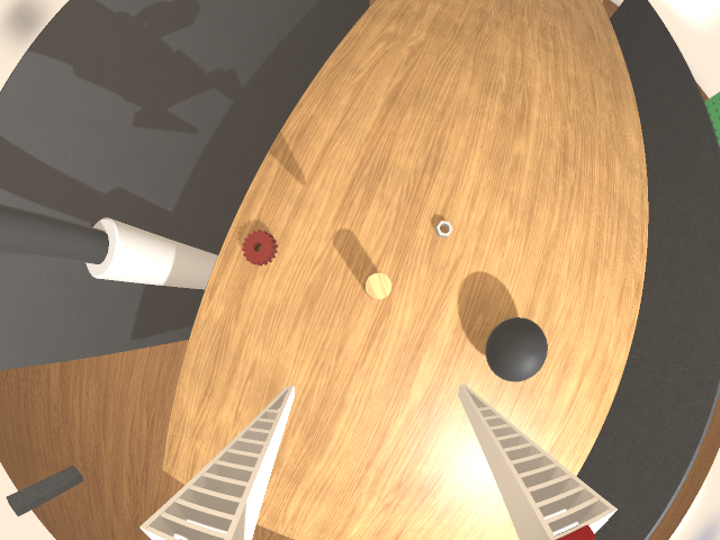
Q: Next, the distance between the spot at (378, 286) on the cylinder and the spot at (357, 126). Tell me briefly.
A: Around 0.202 meters.
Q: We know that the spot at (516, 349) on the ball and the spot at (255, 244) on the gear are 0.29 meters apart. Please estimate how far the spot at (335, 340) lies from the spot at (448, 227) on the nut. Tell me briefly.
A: I get 0.175 meters.
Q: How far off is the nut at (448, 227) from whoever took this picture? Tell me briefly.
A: That's 0.303 meters.
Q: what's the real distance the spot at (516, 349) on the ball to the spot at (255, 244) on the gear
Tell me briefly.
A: From what you told me, 0.29 meters.
